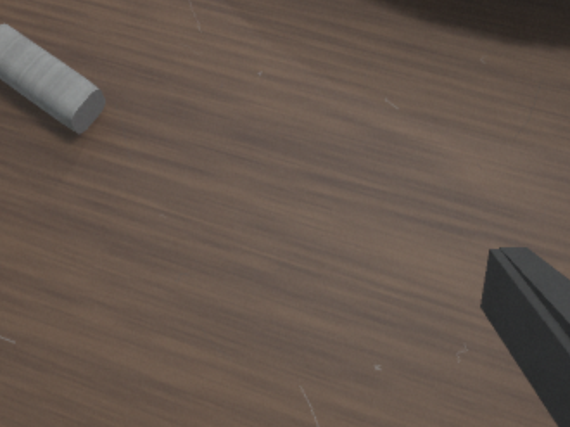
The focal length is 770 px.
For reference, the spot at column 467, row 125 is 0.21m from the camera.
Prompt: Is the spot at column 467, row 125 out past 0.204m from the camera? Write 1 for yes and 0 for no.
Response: 1

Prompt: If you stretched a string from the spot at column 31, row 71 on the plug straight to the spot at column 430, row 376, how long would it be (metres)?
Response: 0.127m

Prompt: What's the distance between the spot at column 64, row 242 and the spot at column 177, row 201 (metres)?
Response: 0.032m

